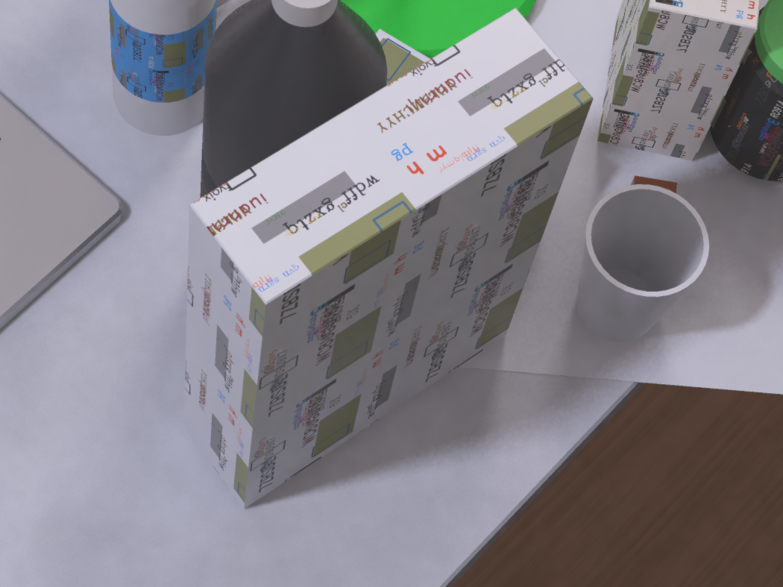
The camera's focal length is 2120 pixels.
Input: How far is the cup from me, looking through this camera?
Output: 122.8 cm
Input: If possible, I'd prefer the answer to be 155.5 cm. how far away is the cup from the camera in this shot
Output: 122.8 cm
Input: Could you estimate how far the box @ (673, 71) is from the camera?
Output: 119.6 cm
